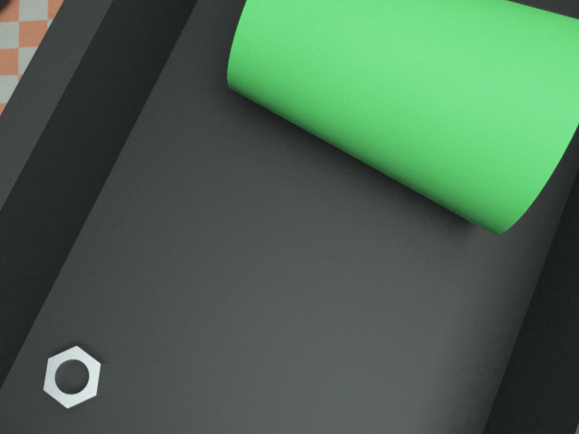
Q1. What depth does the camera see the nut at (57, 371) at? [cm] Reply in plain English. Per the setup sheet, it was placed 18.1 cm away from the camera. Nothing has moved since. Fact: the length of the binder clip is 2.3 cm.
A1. According to the information above, 18.1 centimeters.

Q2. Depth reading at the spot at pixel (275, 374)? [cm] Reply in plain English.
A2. The depth is 18.8 centimeters.

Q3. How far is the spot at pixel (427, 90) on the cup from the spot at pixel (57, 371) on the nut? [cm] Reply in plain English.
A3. Straight line: 12 centimeters.

